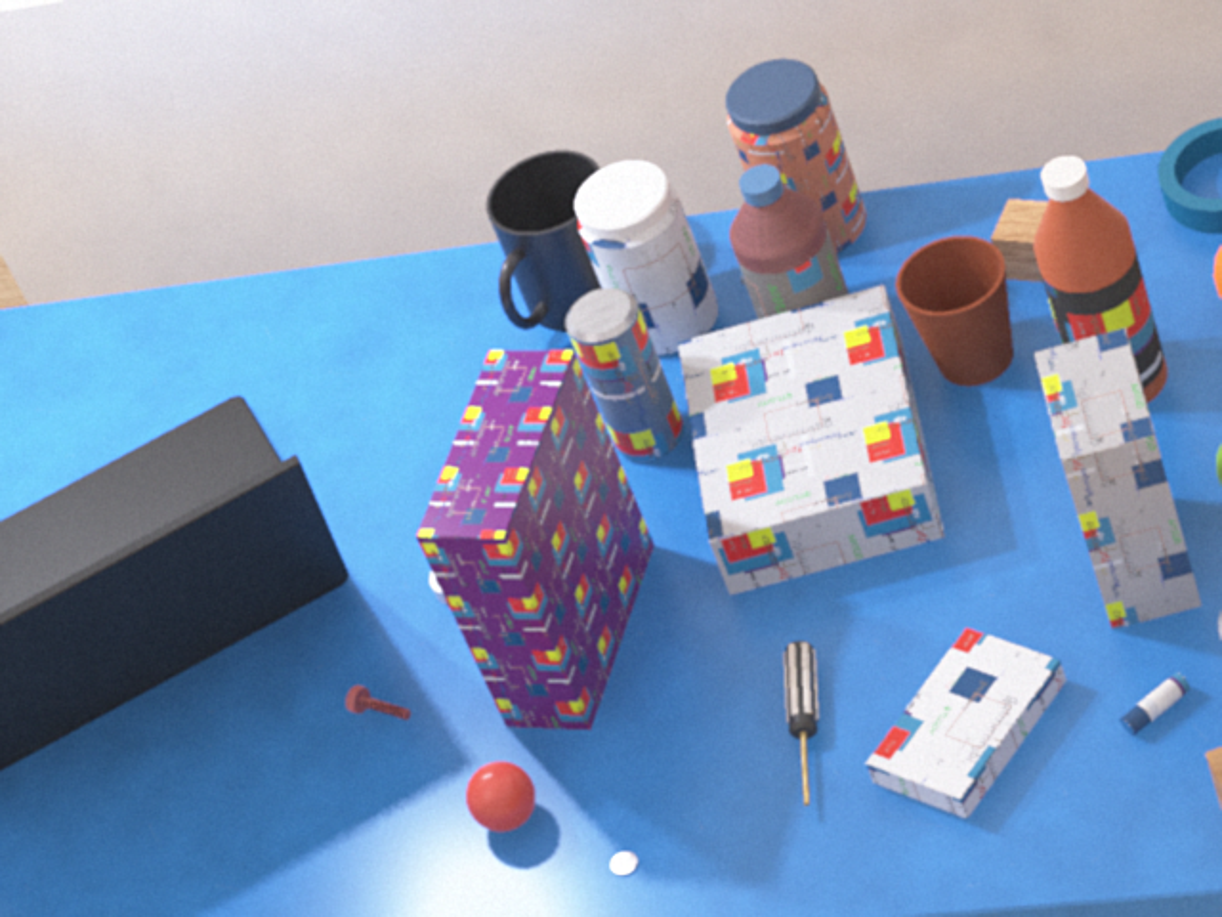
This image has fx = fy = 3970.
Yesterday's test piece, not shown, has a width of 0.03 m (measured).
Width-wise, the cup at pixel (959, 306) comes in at 0.07 m.
